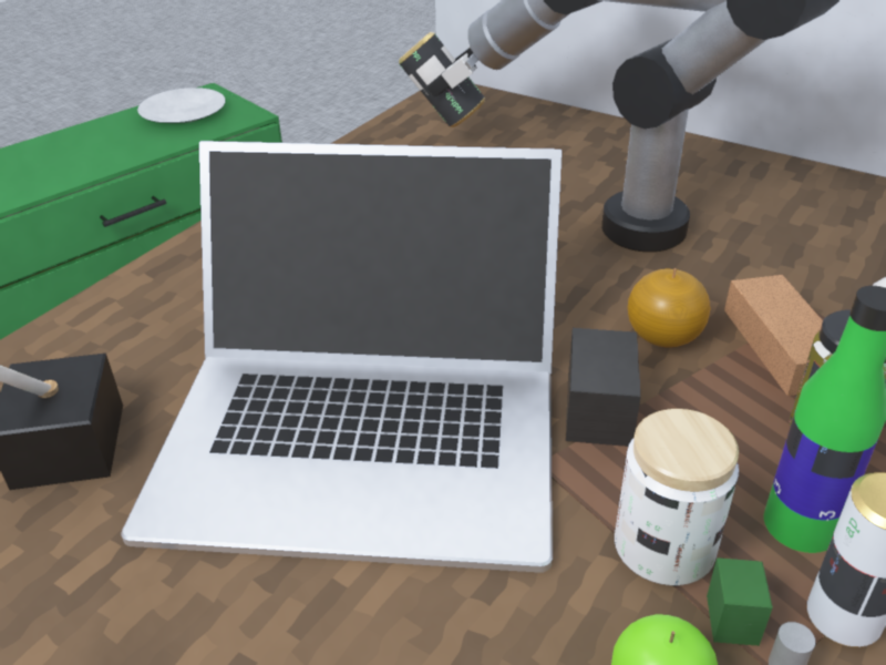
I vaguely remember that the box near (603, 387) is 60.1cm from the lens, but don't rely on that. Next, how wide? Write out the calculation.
Depth ≈ 77.2 cm
Endpoints: (568, 385), (639, 389)
Size in pixels = √((639 − 568)² + (389 − 385)²) = 71 px
Focal length ≈ 870 px
Physical size = depth × size in pixels ÷ focal length = 77.2 × 71 ÷ 870 = 6.3 cm
